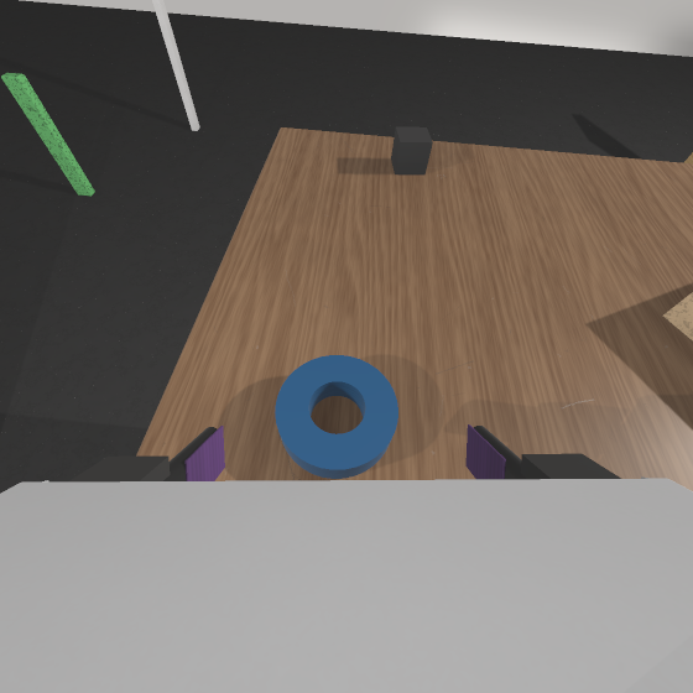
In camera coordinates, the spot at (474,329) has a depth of 25 cm.
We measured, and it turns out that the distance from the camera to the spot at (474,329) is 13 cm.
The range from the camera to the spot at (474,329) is 13 cm.
